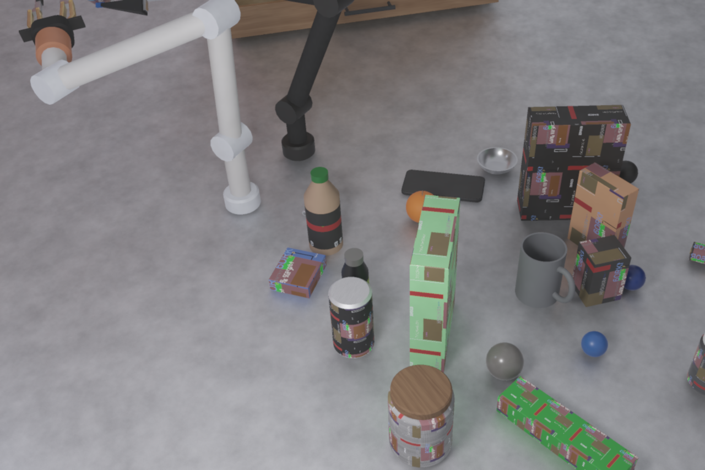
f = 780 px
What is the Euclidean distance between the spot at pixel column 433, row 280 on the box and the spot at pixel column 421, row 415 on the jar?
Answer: roughly 18.5 cm
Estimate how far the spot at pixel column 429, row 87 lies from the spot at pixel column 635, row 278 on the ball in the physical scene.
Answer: About 73.6 cm, straight-line.
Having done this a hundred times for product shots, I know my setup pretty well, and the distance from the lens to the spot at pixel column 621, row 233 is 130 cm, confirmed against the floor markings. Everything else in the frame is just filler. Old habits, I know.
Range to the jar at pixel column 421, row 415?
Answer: Depth: 98.9 cm.
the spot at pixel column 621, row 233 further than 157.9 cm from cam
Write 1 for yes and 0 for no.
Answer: 0
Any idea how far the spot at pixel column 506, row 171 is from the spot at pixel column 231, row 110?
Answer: Straight line: 54.7 cm.
